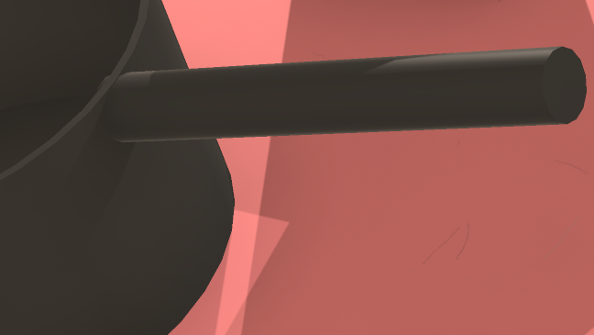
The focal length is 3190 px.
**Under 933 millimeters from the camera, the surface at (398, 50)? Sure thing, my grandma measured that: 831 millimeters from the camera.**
Yes.

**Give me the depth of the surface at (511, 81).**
The surface at (511, 81) is at a depth of 664 millimeters.

